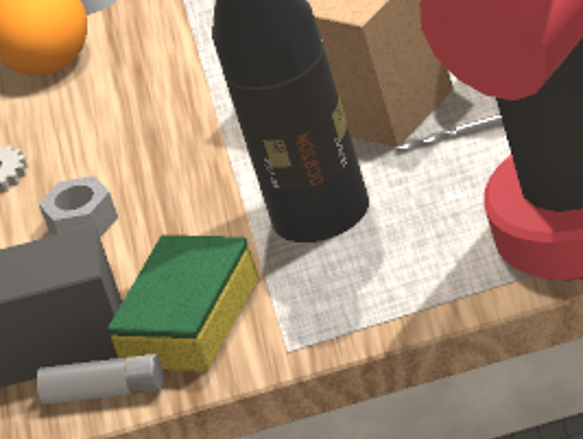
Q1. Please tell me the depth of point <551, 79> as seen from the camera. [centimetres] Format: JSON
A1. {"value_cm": 258}

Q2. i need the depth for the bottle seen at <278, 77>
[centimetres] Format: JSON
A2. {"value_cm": 266}

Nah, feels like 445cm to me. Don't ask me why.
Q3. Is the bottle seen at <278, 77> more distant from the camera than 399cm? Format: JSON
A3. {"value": false}

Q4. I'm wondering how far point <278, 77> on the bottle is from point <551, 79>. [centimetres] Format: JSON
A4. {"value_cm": 17}

